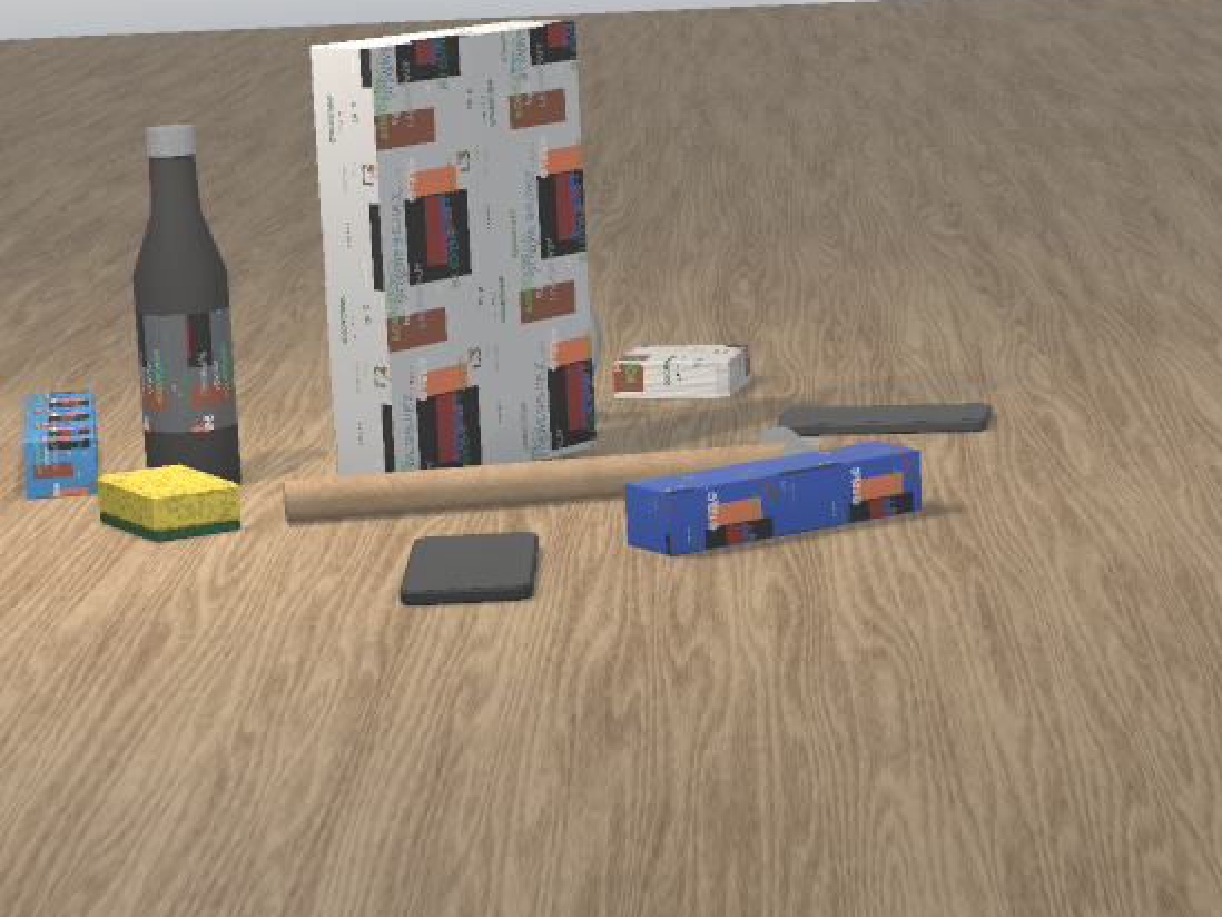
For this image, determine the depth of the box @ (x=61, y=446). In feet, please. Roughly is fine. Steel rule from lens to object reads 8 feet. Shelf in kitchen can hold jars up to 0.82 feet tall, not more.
8 feet from the camera.

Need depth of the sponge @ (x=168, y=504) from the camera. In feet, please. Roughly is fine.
7 feet from the camera.

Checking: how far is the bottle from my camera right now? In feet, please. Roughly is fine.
Depth: 8 feet.

